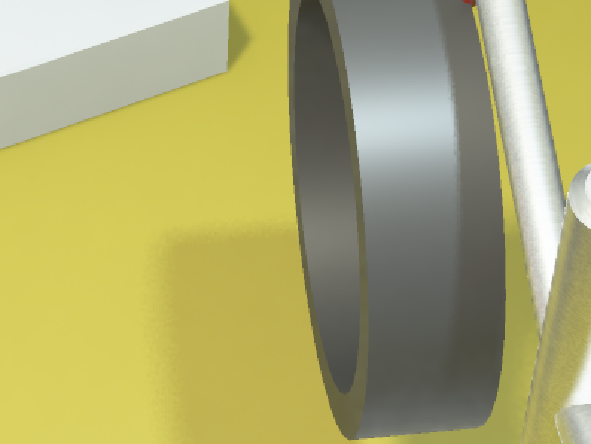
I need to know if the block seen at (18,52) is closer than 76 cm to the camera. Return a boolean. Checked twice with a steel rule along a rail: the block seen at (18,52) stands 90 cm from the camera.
False.

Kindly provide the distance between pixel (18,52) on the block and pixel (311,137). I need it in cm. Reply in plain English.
Straight line: 19 cm.

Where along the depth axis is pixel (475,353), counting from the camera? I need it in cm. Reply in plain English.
Depth: 65 cm.

